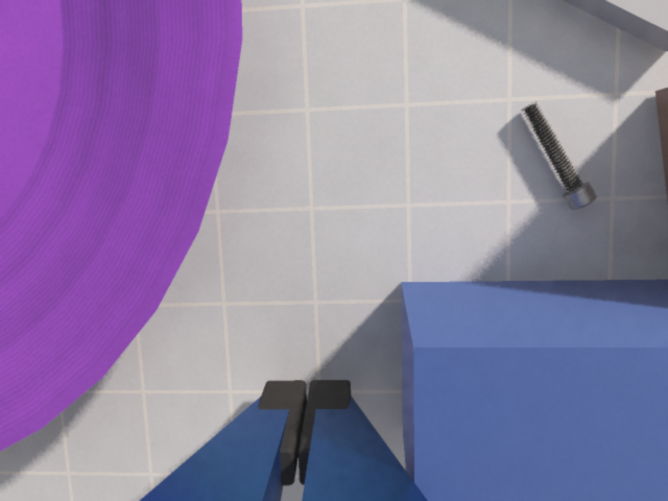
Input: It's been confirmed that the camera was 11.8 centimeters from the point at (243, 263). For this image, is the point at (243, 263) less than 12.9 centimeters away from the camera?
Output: Yes
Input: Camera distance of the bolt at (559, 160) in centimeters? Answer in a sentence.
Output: It's 10.5 centimeters away.
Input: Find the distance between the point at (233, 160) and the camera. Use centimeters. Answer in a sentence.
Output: The depth is 11.5 centimeters.
